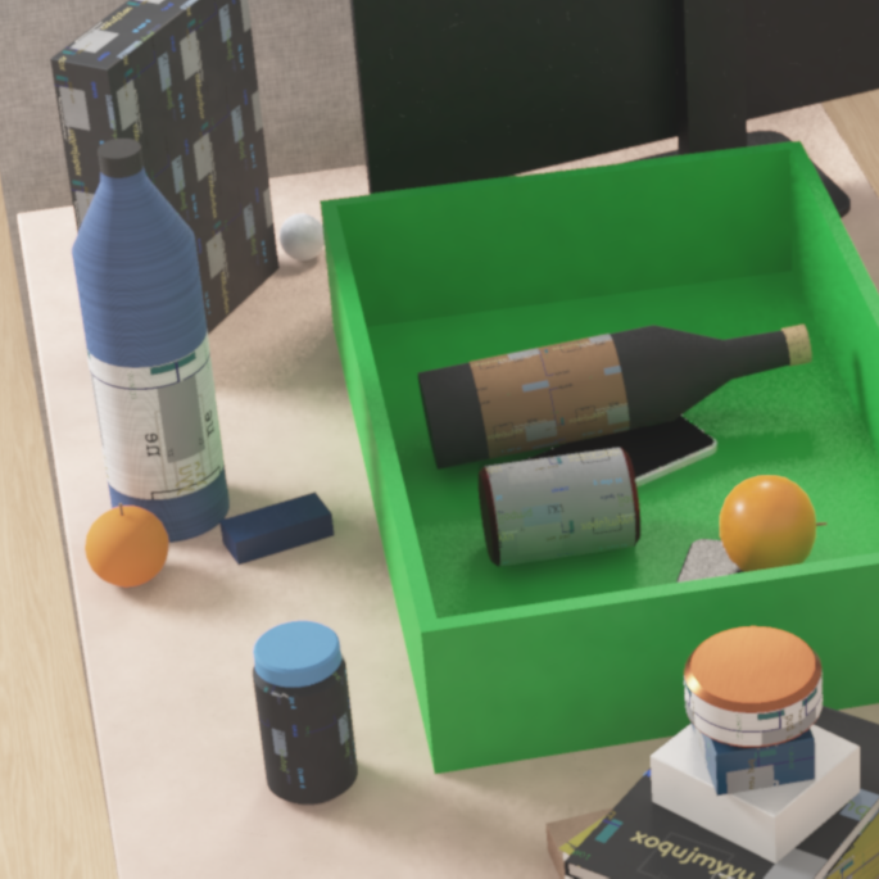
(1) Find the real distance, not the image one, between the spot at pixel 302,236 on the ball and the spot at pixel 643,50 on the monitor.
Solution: 0.33 metres
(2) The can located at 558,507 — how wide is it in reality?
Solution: 0.07 metres
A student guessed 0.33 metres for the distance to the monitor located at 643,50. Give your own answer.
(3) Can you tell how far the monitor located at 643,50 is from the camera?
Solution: 2.74 metres
